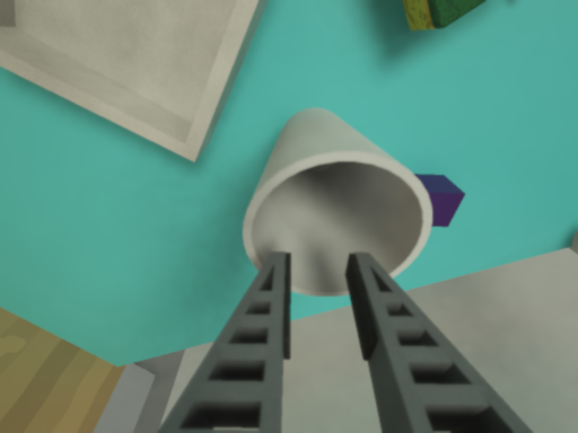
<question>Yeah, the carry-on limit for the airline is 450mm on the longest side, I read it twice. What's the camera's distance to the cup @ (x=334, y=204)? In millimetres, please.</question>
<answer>147mm</answer>
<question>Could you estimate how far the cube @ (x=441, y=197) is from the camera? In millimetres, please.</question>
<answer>163mm</answer>
